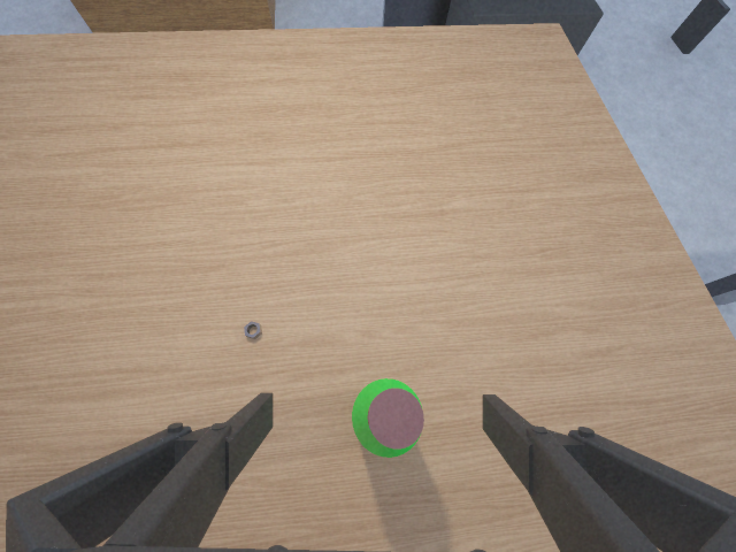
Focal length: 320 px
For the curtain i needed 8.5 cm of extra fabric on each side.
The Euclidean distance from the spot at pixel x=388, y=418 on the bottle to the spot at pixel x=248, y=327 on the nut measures 21.9 cm.
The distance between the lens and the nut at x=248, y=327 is 33.7 cm.
